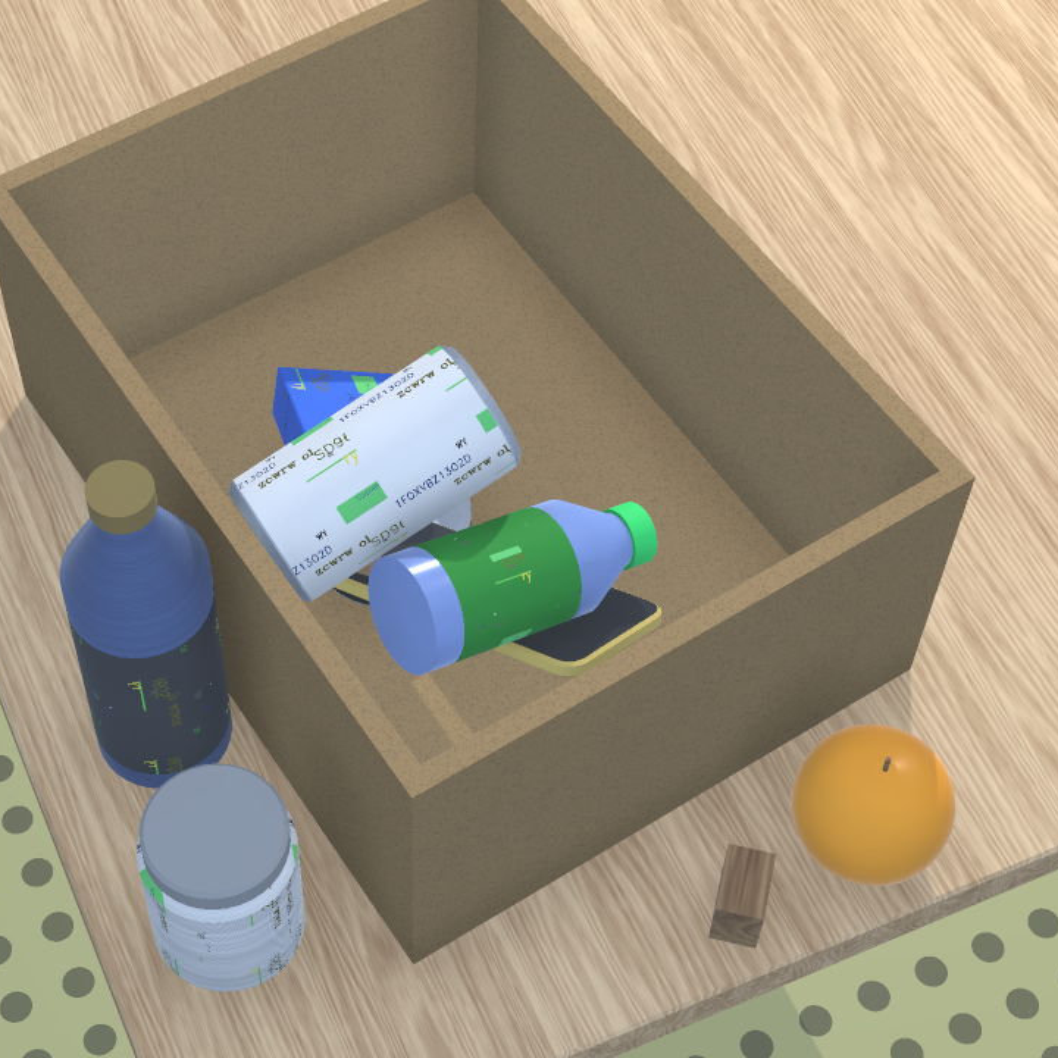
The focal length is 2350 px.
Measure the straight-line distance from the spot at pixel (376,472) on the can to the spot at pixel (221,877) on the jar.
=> About 19.1 cm.
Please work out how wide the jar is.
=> About 6.9 cm.
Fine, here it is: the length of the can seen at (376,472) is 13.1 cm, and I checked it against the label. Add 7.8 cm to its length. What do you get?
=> 20.9 cm.
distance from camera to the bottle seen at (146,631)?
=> About 112.4 cm.
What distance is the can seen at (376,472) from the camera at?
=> About 112.9 cm.
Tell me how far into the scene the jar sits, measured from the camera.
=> About 110.5 cm.
